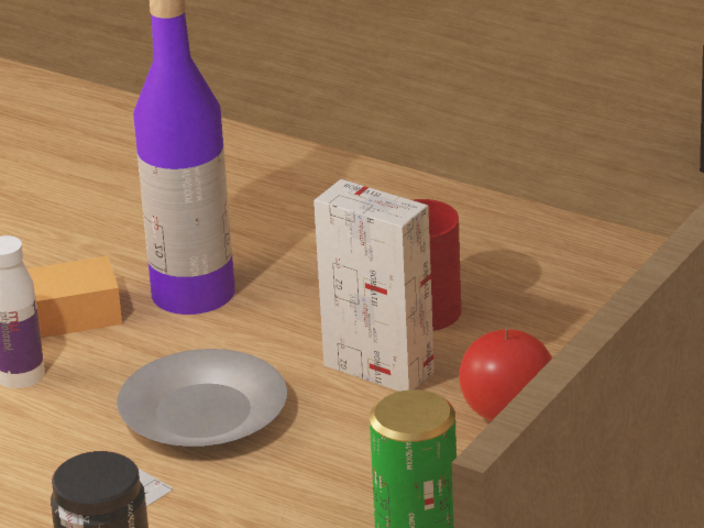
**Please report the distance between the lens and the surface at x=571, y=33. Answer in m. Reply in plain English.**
4.93 metres from the camera.

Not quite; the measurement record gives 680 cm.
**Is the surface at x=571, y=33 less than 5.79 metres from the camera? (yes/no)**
No

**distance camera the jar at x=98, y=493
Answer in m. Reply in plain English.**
Depth: 2.85 metres.

